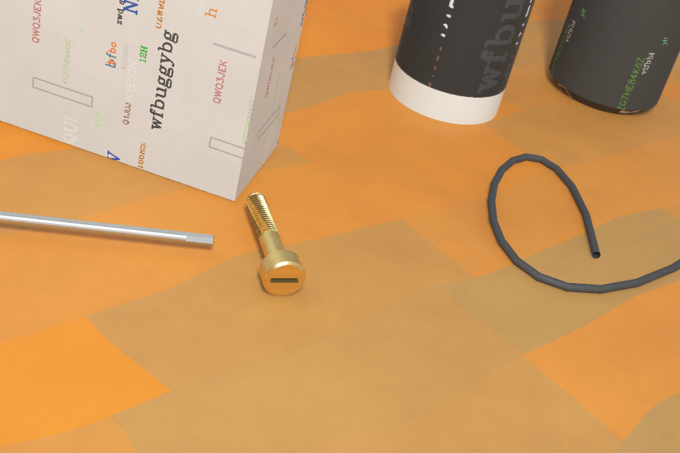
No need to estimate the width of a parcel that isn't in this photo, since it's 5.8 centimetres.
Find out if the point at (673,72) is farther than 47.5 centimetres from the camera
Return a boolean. true
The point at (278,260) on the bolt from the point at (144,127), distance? approximately 8.6 centimetres
